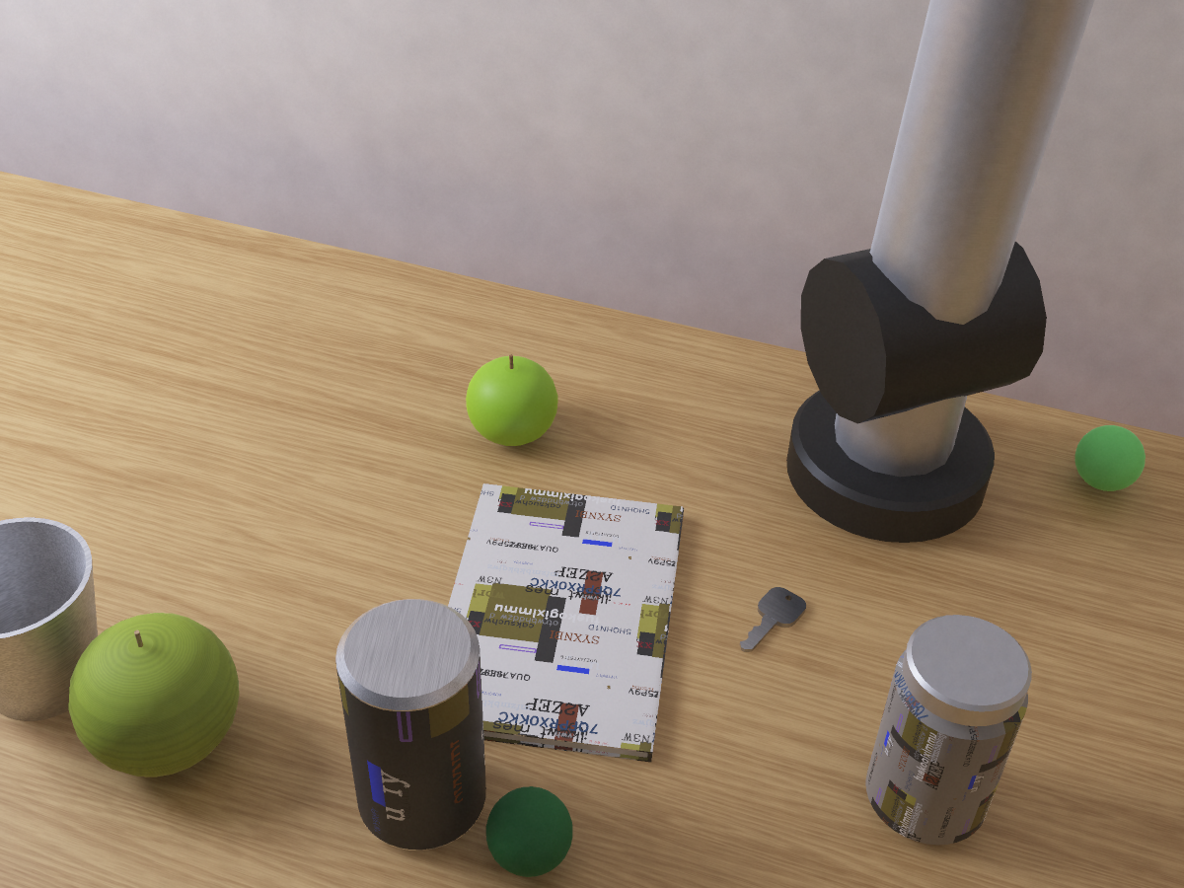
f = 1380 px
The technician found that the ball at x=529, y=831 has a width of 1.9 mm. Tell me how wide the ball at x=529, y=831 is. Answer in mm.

It looks closer to 41 mm, so I'd double-check that 1.9 mm.

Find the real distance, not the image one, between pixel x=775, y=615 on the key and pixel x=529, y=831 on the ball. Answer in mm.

roughly 222 mm

